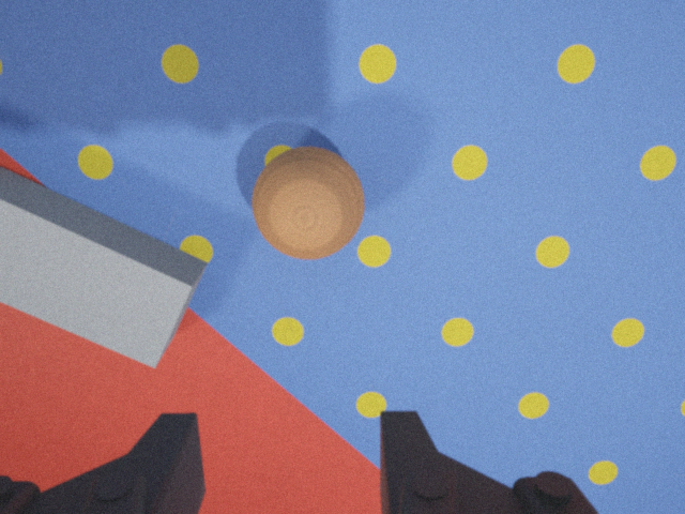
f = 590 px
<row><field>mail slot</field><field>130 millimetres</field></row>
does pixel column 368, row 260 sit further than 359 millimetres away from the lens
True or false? False
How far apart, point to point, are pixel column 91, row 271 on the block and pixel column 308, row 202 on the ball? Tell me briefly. They're about 86 millimetres apart.
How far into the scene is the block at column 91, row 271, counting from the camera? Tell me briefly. The camera is 212 millimetres from the block at column 91, row 271.
